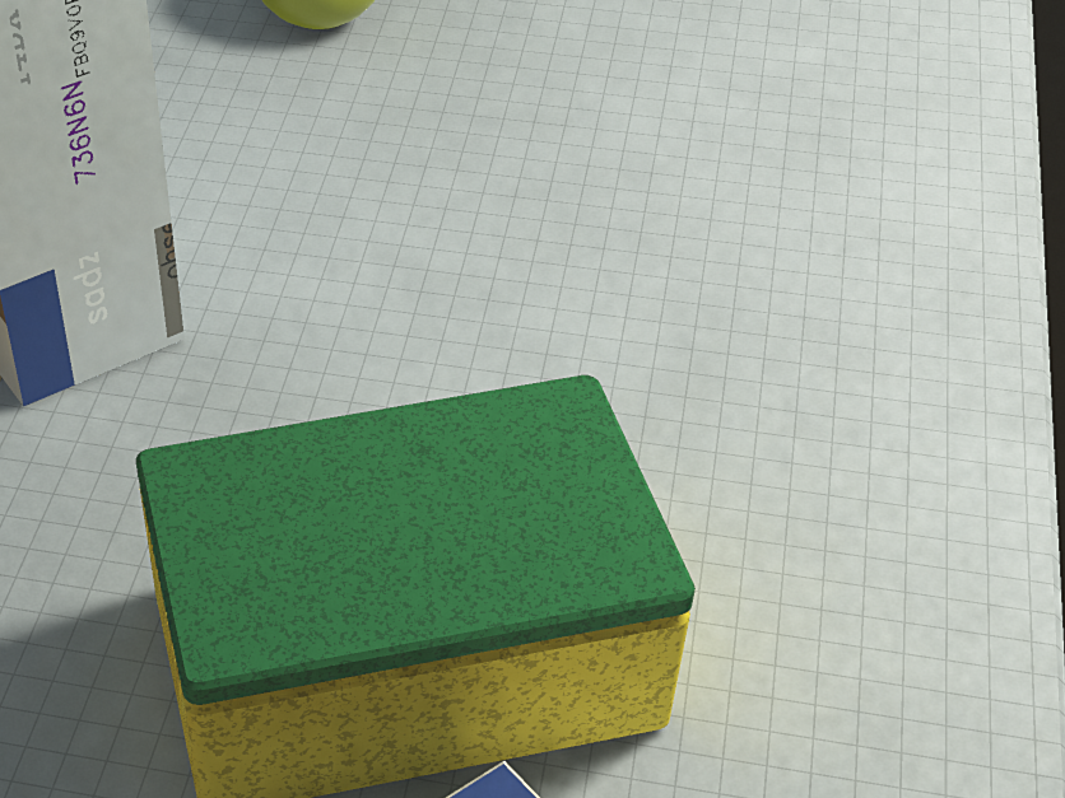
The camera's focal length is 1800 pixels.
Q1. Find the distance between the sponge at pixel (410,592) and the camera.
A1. about 31.4 cm

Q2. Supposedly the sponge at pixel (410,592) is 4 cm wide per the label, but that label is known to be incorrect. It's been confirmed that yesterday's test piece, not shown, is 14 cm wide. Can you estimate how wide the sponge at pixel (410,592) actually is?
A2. about 9.1 cm

